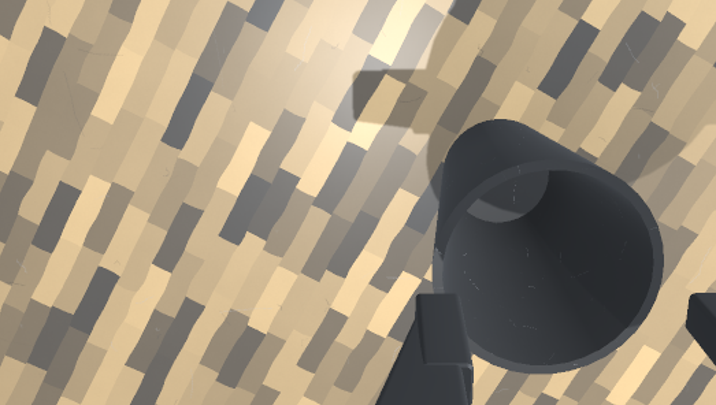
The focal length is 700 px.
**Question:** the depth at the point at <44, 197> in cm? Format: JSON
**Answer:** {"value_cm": 29.9}

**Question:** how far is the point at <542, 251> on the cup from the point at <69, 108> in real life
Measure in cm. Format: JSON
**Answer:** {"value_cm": 19.4}

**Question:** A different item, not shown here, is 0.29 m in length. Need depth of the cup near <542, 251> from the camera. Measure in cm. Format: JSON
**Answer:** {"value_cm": 26}

